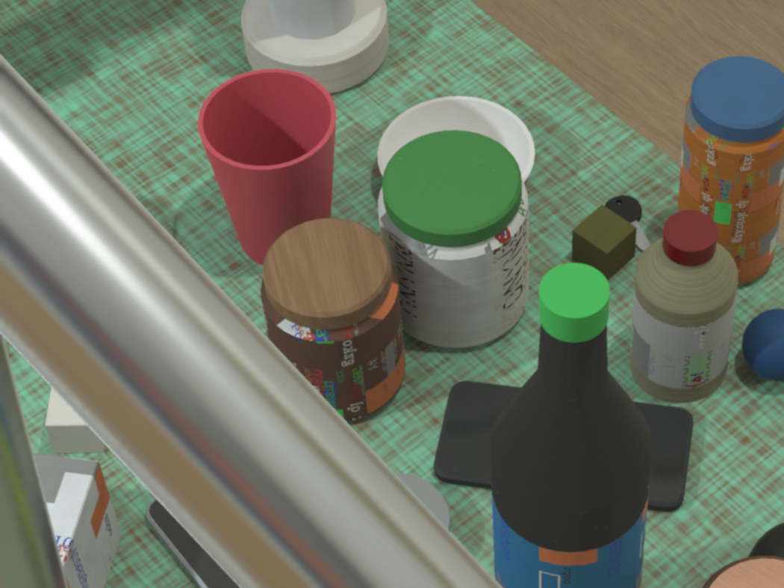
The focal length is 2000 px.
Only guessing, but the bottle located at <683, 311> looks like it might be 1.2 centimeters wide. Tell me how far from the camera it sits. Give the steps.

Actual span ≈ 5.7 cm
Endpoints: (633, 301), (734, 311)
Span in pixels = √((734 − 633)² + (311 − 301)²) = 101 px
Depth = focal length × actual span / span in pixels = 2000 × 5.7 / 101 = 112.9 cm
